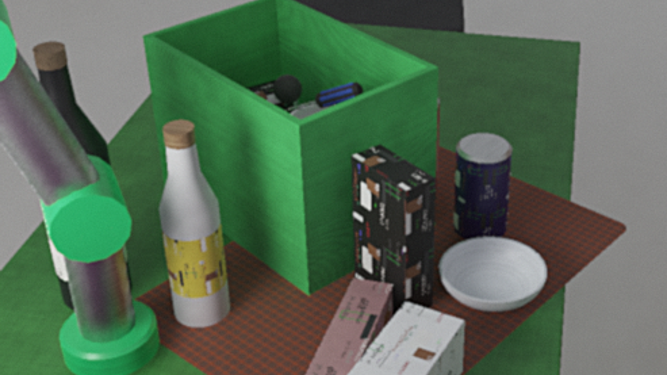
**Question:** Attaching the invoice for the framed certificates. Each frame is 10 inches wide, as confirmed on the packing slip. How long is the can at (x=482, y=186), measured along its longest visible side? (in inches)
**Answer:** 5

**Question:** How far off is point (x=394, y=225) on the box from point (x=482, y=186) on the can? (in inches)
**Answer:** 6.5

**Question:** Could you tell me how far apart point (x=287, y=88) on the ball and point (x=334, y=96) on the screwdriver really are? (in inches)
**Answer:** 4.4

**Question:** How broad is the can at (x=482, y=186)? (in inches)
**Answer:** 2.5

